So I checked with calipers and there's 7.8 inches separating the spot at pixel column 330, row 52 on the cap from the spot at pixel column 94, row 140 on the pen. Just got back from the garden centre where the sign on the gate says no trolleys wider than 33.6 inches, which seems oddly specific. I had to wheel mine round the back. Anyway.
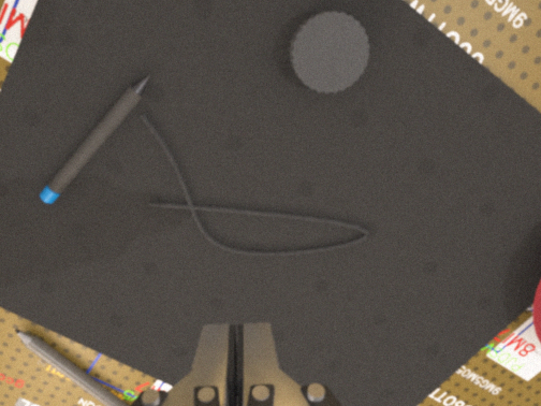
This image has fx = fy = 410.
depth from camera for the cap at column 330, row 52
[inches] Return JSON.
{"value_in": 11.7}

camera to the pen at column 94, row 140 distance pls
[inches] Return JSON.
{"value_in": 13.1}

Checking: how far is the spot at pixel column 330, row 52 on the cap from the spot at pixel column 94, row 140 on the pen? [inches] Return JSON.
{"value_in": 7.8}

